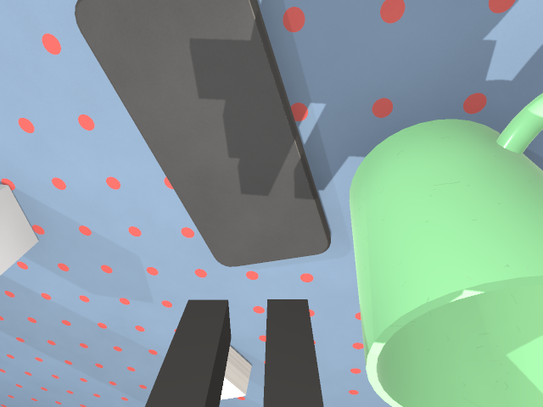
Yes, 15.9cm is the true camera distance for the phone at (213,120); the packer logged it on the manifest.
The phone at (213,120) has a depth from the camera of 15.9cm.
